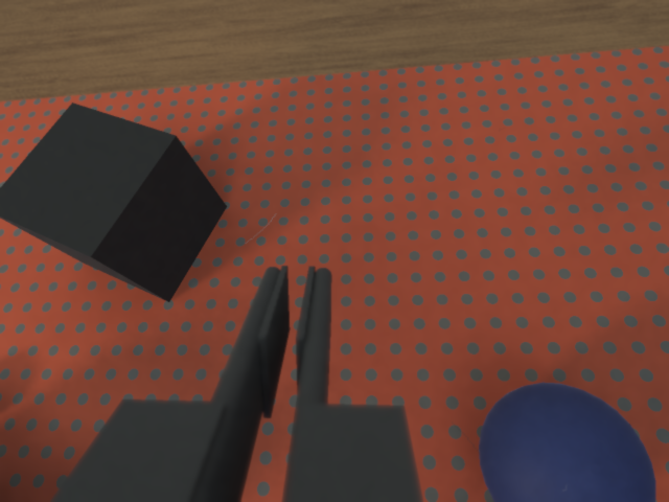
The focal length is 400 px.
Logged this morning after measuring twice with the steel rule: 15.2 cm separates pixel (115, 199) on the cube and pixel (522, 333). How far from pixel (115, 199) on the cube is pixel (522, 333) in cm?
15.2 cm
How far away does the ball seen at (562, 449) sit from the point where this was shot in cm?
approx. 9.7 cm
